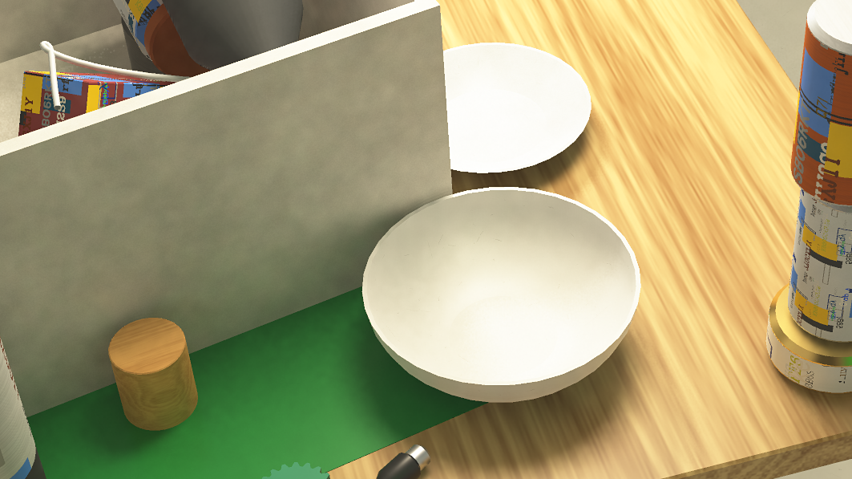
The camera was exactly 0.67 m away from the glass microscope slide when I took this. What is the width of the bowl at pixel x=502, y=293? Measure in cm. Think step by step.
Depth ≈ 116.7 cm
Edges: (362, 294), (639, 294)
Apparent size = 639 - 362 = 277 px
Focal length ≈ 1750 px
Physical size = depth · apparent size / focal length = 116.7 · 277 / 1750 = 18.5 cm
